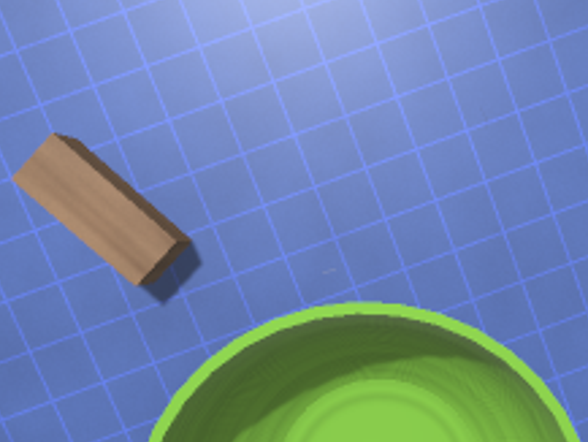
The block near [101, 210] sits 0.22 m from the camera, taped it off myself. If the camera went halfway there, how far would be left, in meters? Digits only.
0.11

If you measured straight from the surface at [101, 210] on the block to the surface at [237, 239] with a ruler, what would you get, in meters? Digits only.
0.037

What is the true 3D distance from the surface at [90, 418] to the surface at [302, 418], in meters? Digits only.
0.065

